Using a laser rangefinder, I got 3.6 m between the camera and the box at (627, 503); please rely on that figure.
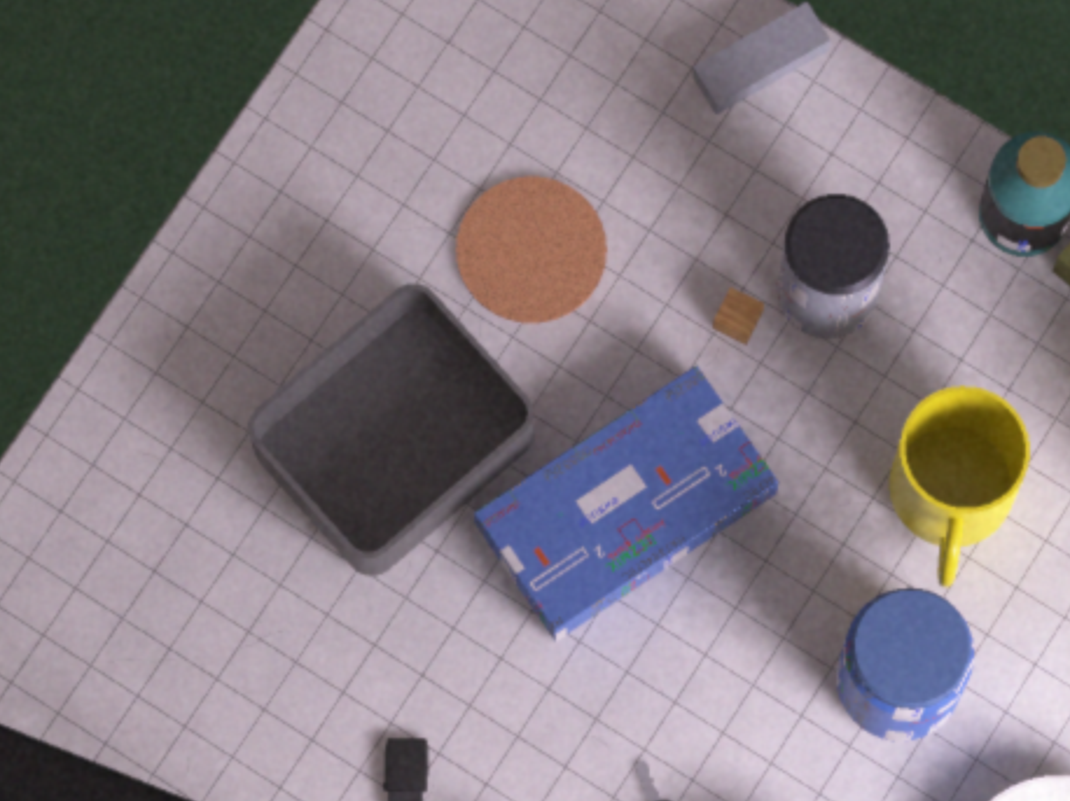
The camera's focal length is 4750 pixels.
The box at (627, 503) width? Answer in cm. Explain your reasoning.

Distance = 360.0 cm (your figure)
Opposite edges: (584, 439), (667, 563)
Apparent size = √((667 - 584)² + (563 - 439)²) = 149 px
True size = distance · apparent size / focal length = 360.0 · 149 / 4750 = 11.3 cm
